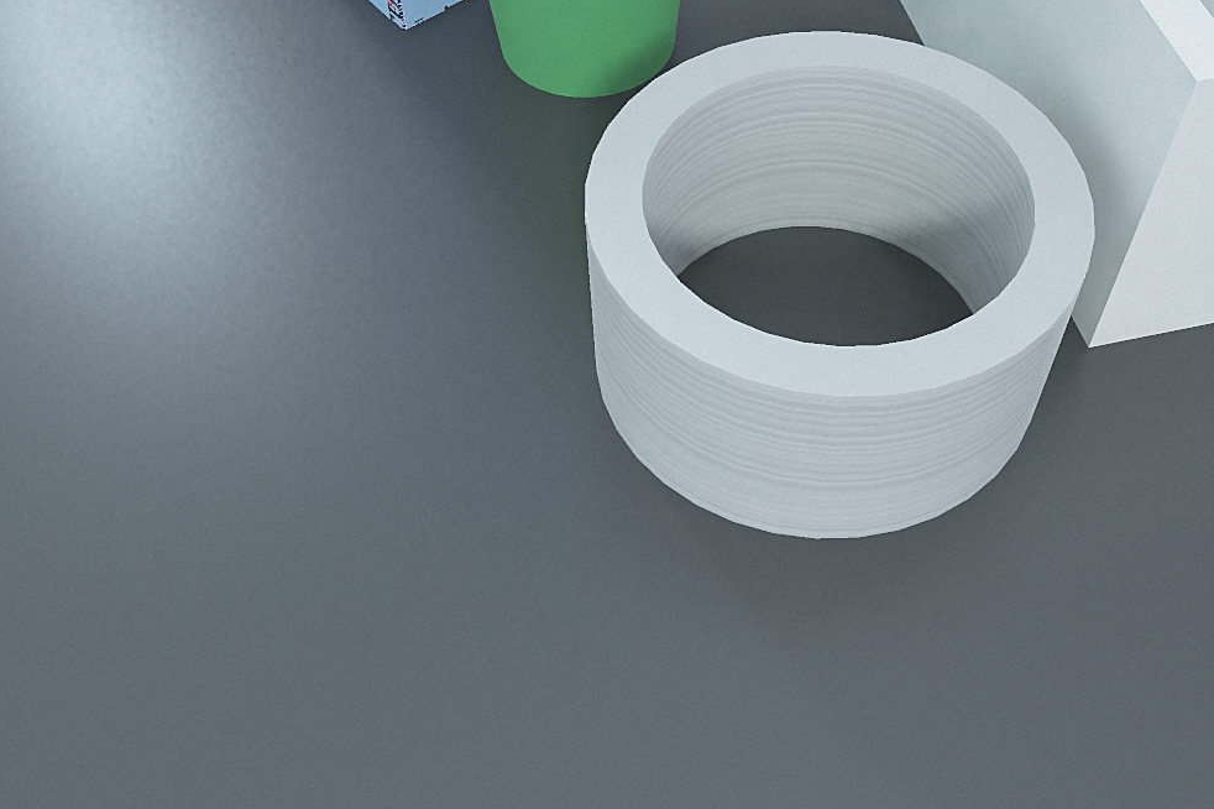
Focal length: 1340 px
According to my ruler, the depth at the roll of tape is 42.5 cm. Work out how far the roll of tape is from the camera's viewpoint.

Seen from the camera, the roll of tape lies at a depth of 42.5 cm.

